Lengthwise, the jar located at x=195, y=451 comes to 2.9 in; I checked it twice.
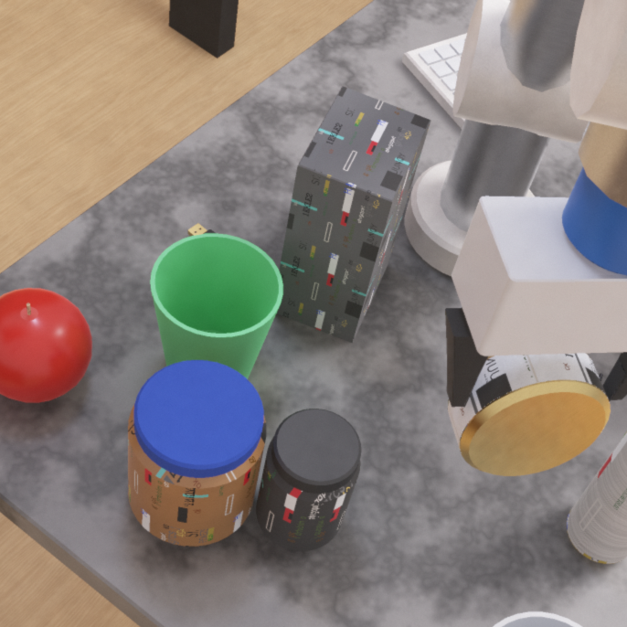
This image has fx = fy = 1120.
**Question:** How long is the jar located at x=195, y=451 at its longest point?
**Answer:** It's 2.9 in long.

